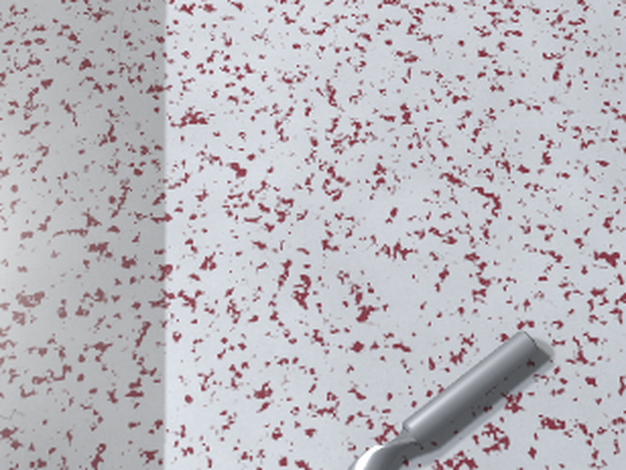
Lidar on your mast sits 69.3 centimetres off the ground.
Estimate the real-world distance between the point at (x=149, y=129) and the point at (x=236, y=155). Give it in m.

0.027

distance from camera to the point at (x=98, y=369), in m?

0.246

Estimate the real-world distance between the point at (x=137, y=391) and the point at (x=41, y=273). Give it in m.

0.043

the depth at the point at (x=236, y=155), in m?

0.271

